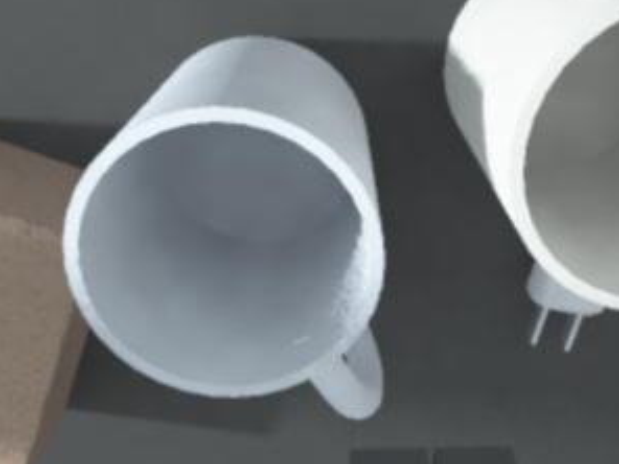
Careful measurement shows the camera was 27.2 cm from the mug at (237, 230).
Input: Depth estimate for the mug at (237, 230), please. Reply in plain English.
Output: Based on your figure, 27.2 cm.
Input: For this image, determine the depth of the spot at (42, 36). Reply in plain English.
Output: 25.3 cm from the camera.
